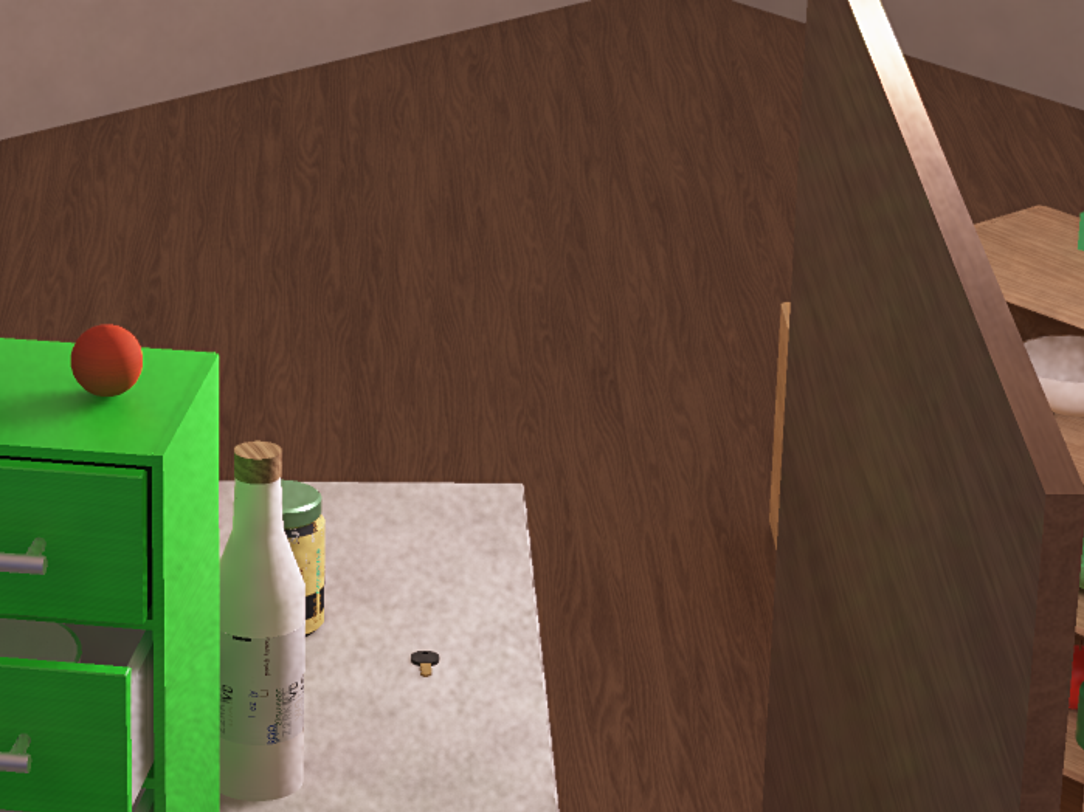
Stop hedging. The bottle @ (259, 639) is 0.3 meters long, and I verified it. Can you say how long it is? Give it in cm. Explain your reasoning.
Actual size = 30.0 cm (as stated)
Answer: 30.0 cm
